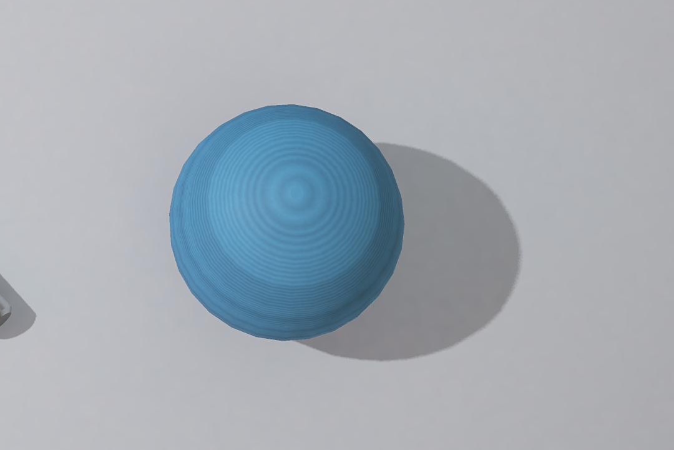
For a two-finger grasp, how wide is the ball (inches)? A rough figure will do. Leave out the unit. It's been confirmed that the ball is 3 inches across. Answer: 3
